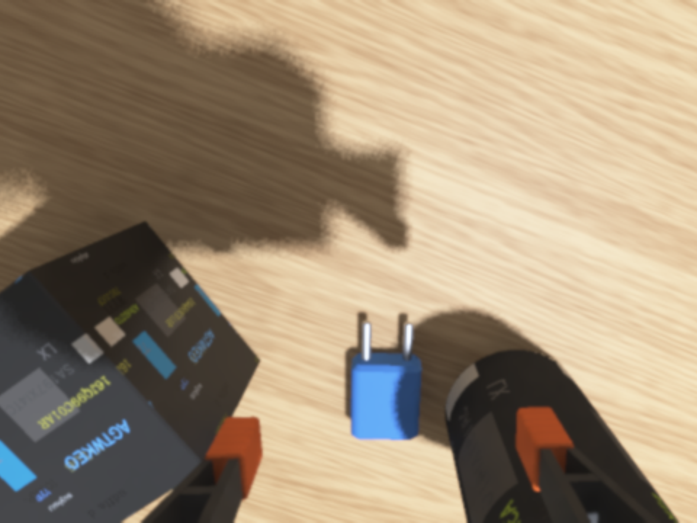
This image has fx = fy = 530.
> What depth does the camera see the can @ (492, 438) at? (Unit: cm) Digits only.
19.4
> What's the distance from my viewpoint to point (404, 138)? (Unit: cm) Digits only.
23
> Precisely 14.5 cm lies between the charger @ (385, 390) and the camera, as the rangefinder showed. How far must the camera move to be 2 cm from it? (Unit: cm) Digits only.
12.5
